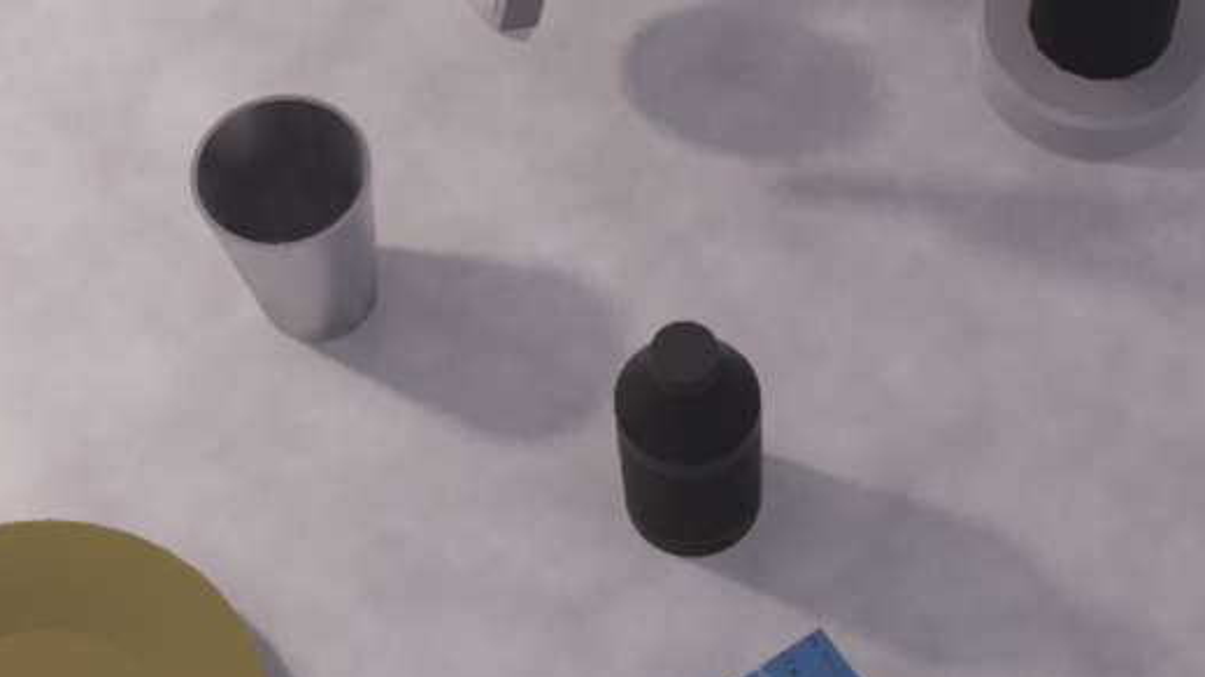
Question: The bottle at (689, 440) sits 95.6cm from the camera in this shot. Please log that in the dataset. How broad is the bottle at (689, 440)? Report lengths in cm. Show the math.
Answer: Distance from the camera = 95.6 cm (from the question)
Opposite edges: (620, 441), (760, 437)
Apparent span = √((760 - 620)² + (441 - 437)²) = 140 px
Focal length ≈ 2560 px
Physical span = distance from the camera · apparent span / focal length = 95.6 · 140 / 2560 = 5.2 cm
